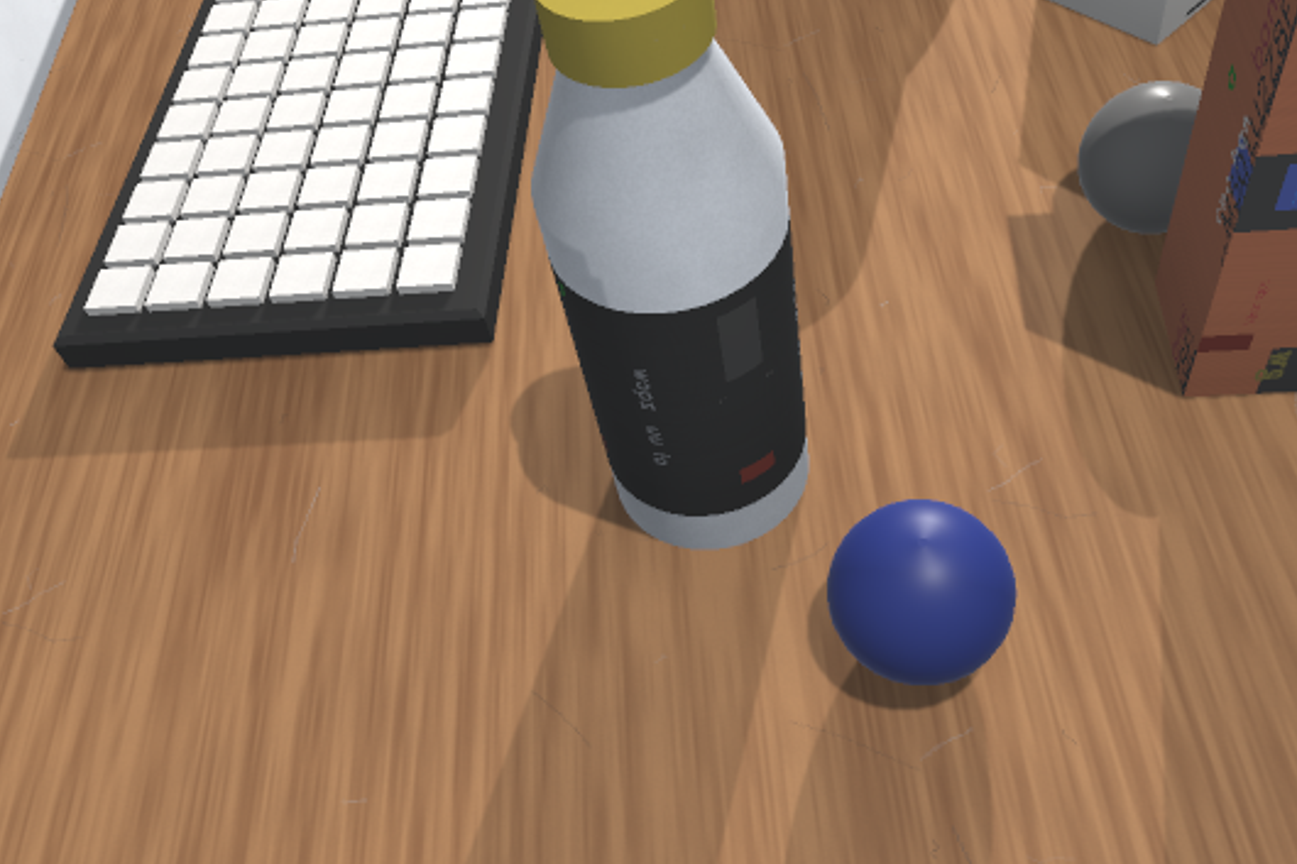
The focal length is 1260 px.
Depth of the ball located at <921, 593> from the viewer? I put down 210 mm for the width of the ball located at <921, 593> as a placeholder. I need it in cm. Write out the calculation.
Actual size: about 3.8 cm
Opposite edges: (828, 592), (1014, 592)
Apparent size = 1014 - 828 = 186 px
Distance = focal length * actual size / apparent size = 1260 * 3.8 / 186 = 25.7 cm
